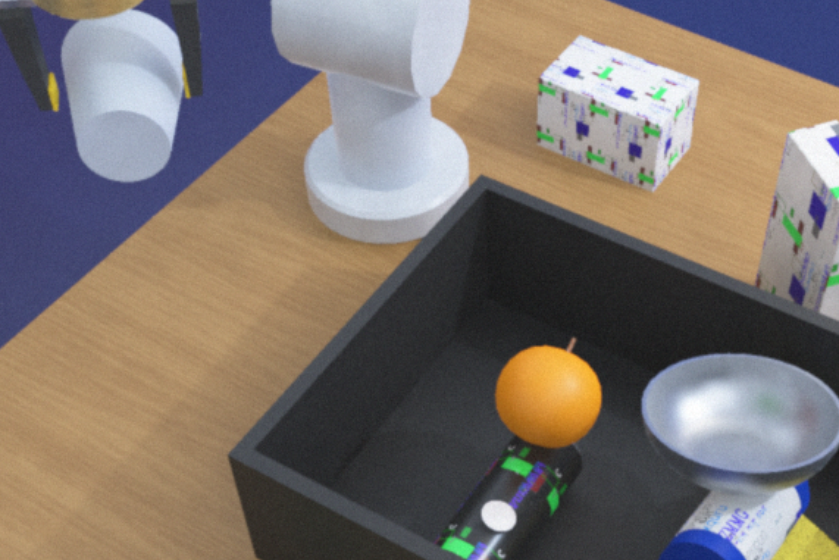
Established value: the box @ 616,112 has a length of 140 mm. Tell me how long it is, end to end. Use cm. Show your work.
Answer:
True size: about 14.0 cm (given)
No estimate is needed, so the answer is 14.0 cm.
